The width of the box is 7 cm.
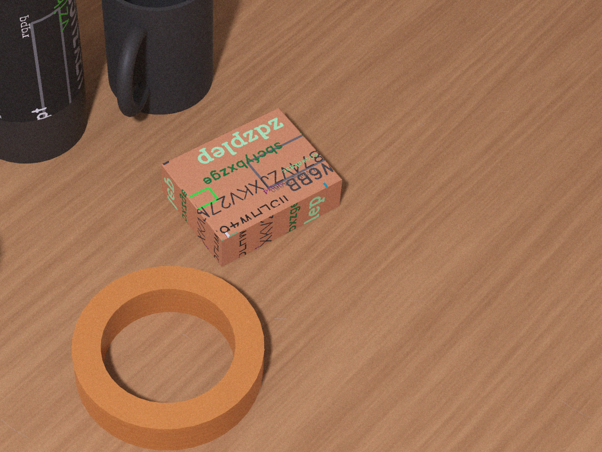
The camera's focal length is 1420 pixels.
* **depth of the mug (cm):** 67
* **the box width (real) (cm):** 7
